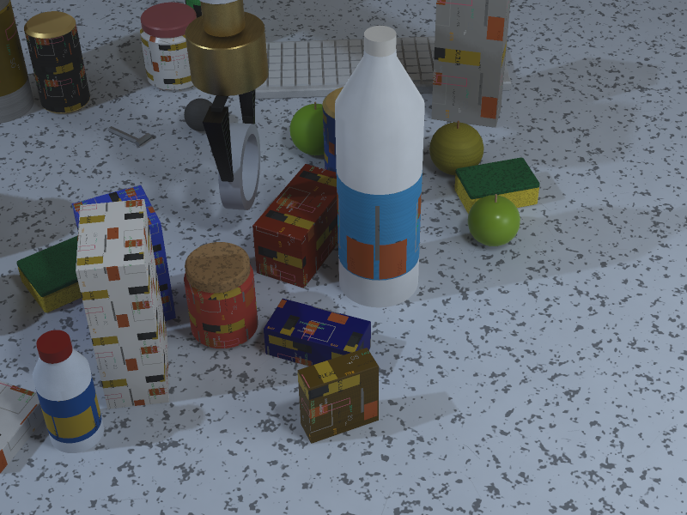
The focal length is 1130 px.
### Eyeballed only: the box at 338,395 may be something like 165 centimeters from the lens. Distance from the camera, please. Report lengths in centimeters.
I'd say 105 centimeters.

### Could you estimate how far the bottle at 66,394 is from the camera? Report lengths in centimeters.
That's 103 centimeters.

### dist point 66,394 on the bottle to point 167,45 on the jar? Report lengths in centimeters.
About 62 centimeters apart.

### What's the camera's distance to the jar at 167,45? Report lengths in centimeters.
Depth: 150 centimeters.

